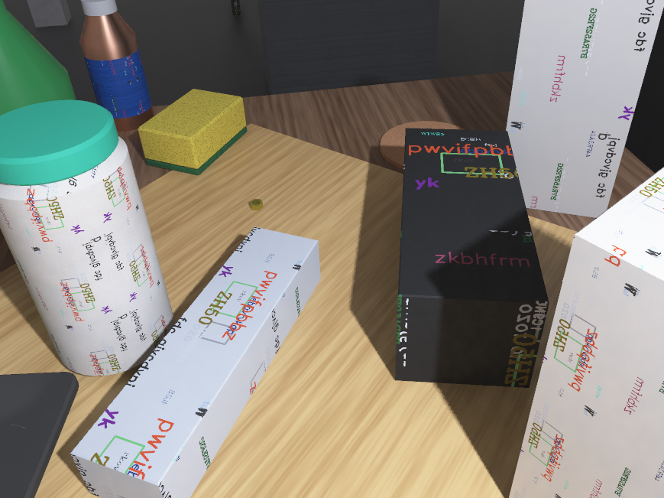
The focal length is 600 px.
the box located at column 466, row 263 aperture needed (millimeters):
78
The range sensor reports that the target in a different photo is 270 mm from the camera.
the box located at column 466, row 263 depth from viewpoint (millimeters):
338
